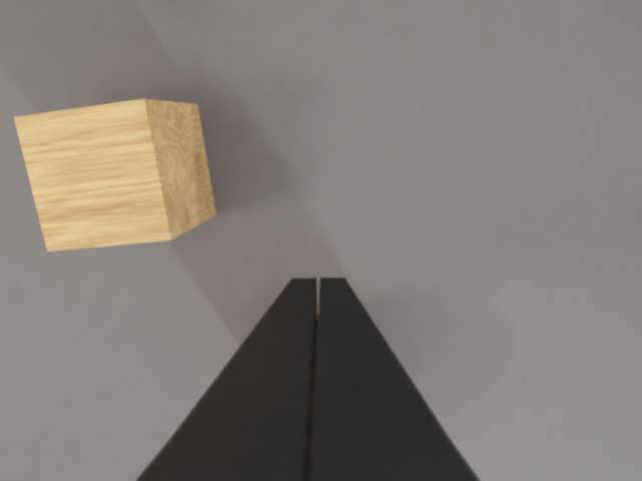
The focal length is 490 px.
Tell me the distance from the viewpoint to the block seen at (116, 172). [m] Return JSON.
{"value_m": 0.128}
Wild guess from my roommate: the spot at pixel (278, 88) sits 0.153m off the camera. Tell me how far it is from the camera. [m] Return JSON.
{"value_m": 0.154}
